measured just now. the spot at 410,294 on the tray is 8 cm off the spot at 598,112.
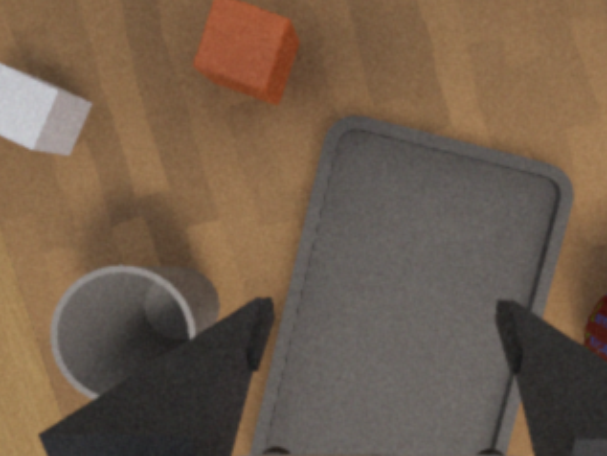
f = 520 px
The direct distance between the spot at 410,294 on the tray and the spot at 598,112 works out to 8 cm.
